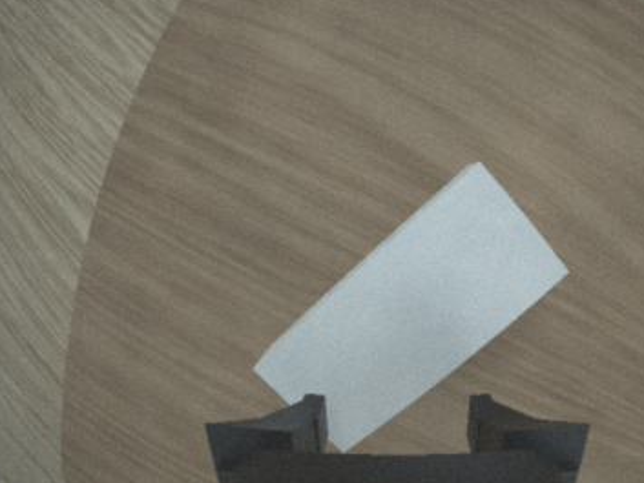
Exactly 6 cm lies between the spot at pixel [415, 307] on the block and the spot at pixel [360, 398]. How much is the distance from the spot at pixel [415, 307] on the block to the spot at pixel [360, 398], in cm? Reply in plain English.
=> Straight-line distance, the spot at pixel [415, 307] on the block to the spot at pixel [360, 398]: 6 cm.
